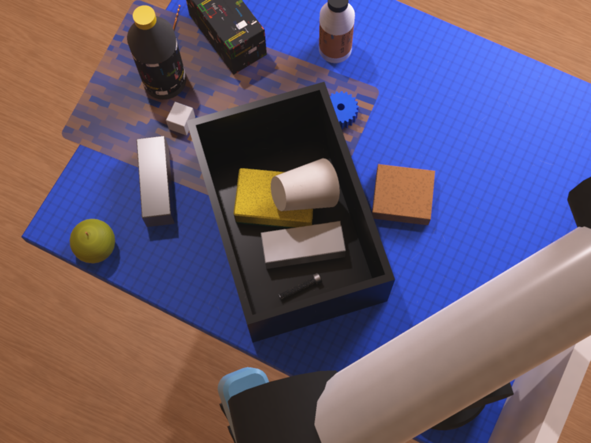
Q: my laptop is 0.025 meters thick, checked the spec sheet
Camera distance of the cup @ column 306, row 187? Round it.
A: Roughly 1.22 meters.
